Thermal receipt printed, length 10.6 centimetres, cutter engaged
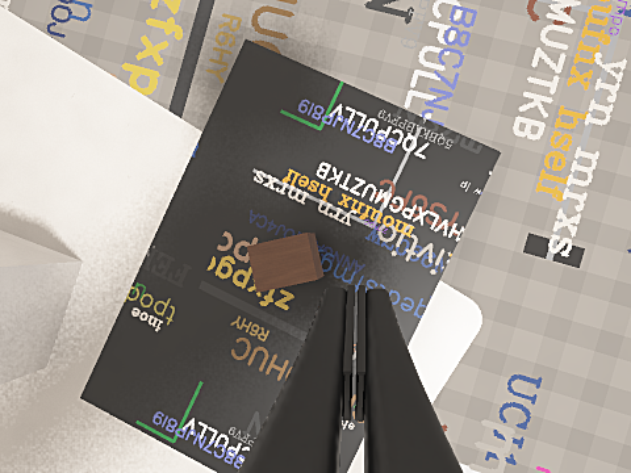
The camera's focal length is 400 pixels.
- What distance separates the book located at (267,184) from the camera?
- The book located at (267,184) sits about 19.3 centimetres away.
